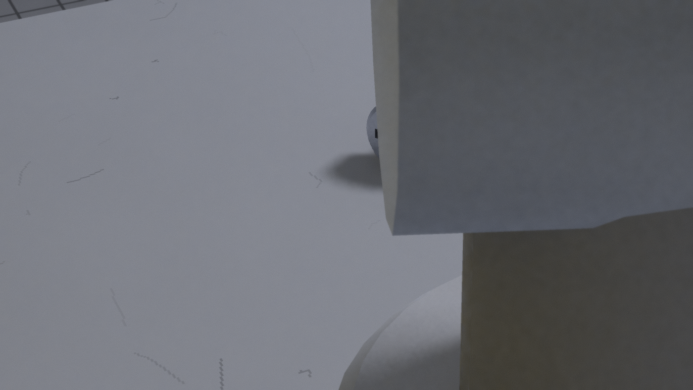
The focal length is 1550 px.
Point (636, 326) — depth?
24.2 centimetres

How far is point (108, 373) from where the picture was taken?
36.3 centimetres

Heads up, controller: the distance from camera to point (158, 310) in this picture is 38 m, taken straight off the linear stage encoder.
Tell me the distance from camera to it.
I think there's been a mix-up: it looks like 38.3 centimetres, not 38 m.

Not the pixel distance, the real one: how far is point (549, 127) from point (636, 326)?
4.8 centimetres

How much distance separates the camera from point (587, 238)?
23.7 centimetres

